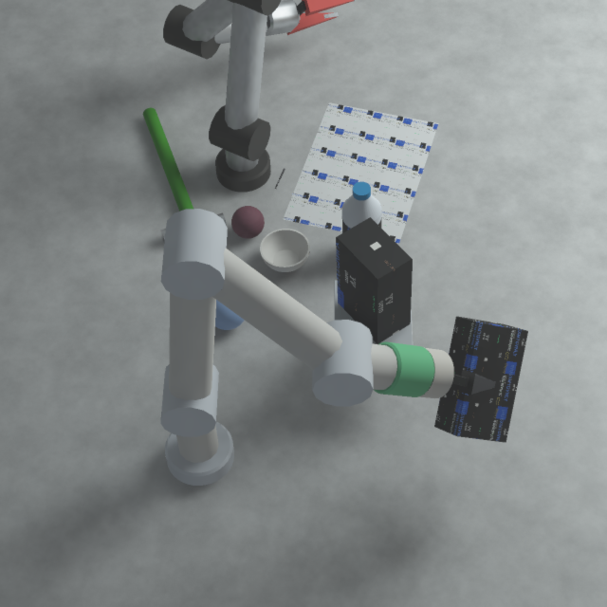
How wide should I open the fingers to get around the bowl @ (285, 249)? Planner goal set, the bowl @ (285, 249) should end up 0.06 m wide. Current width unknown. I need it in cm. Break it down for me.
Depth ≈ 247.0 cm
Edges: (260, 250), (309, 250)
Apparent span = 309 - 260 = 49 px
Focal length ≈ 1450 px
Real span = depth · apparent span / focal length = 247.0 · 49 / 1450 = 8.3 cm
